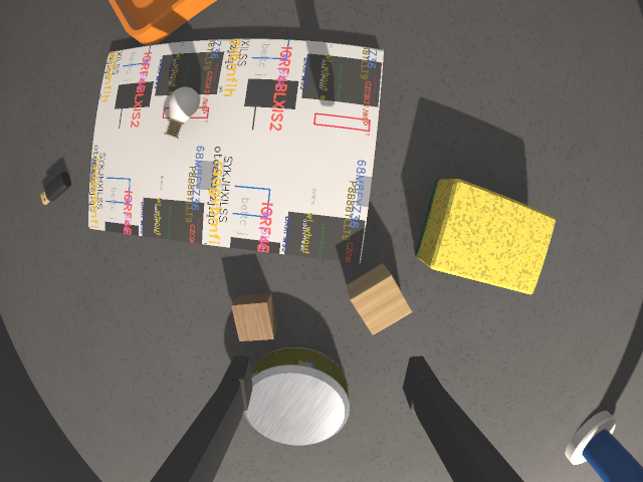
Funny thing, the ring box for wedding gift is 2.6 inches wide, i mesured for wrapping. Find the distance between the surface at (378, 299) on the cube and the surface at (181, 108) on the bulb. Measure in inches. About 7.2 inches
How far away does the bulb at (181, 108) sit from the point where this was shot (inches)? About 7.1 inches
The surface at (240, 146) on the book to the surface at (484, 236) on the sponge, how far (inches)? About 6.9 inches
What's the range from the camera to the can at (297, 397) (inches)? About 8.2 inches
